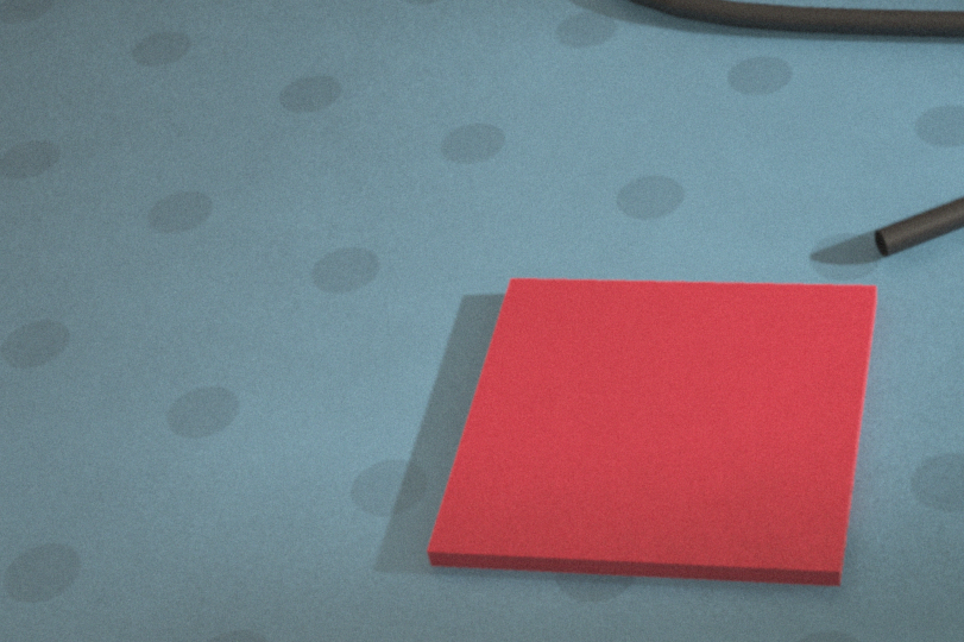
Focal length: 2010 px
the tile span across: 8 centimetres
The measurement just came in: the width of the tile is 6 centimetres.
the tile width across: 6 centimetres
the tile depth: 30 centimetres
